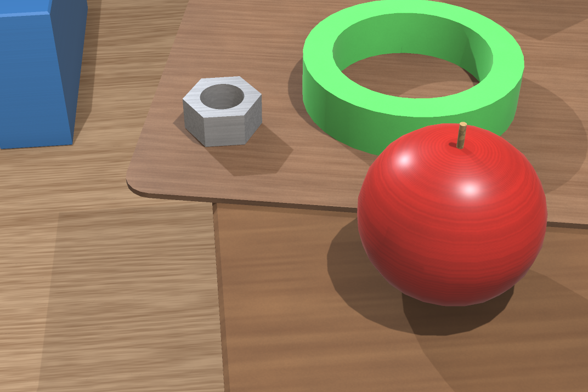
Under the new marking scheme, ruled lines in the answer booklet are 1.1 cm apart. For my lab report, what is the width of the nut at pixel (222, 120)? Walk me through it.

Depth: about 45.5 cm
Edges: (184, 113), (261, 109)
Size in the image = sqrt((261 - 184)^2 + (113 - 109)^2) = 77 px
Focal length: about 970 px
Real size = depth * size in the image / focal length = 45.5 * 77 / 970 = 3.6 cm
